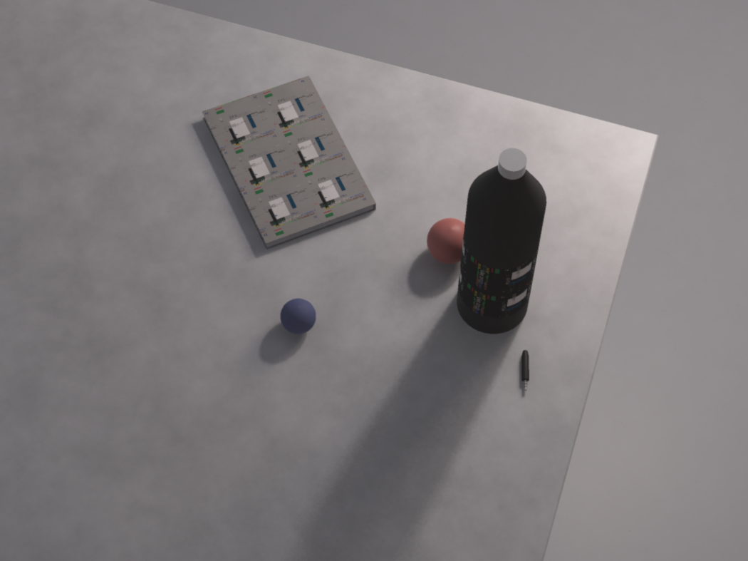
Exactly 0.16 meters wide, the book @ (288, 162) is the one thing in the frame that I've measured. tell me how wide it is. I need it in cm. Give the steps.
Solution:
True size ≈ 16.0 cm, as given
No estimate is needed, so the answer is 16.0 cm.
